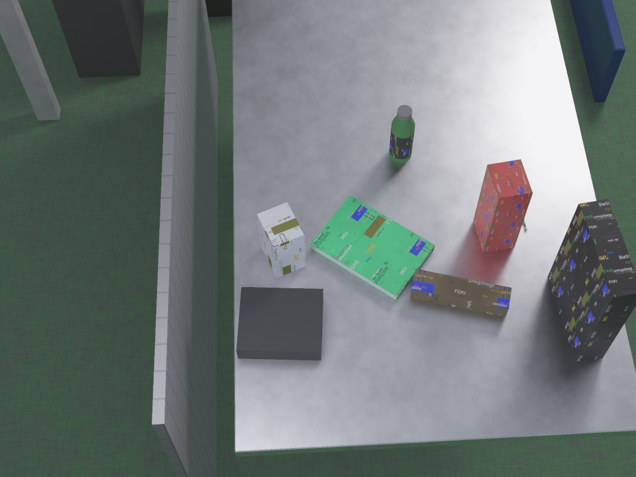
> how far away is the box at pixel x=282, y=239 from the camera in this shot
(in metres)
1.8
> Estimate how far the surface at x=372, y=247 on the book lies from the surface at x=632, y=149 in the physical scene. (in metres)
1.2
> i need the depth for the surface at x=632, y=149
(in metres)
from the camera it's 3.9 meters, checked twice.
3.9
